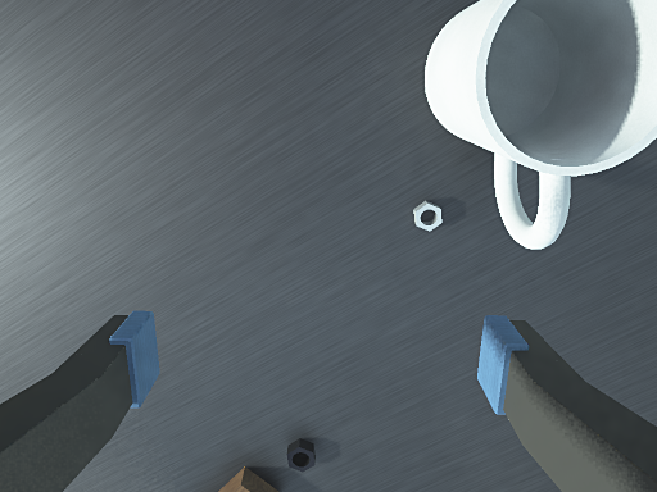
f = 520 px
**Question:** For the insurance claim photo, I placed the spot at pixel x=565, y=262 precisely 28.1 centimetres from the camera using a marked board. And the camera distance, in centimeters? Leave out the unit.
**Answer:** 28.1

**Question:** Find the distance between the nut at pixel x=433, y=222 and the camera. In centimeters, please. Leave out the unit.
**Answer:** 27.1

